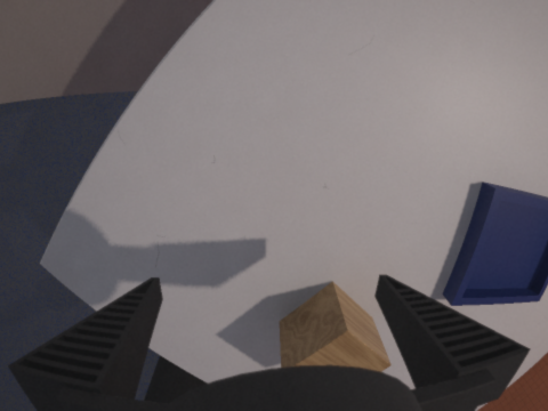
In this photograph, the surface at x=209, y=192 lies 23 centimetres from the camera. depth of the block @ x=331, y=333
Around 21 centimetres
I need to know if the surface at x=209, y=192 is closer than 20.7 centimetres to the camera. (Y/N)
N
